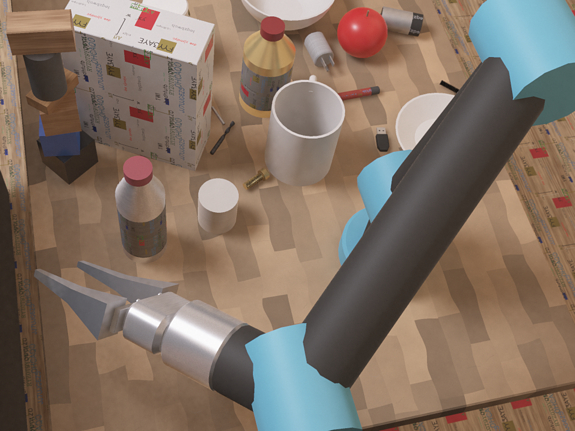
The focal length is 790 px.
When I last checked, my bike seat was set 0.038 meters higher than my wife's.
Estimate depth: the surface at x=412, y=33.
1.166 meters
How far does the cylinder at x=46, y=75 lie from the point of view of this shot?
0.832 meters
